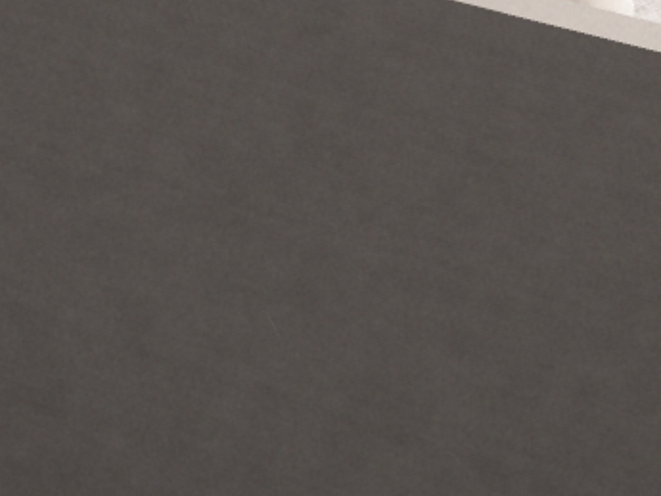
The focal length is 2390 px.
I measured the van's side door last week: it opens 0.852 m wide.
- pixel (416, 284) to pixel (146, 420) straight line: 0.054 m.
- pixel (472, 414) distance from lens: 0.293 m.
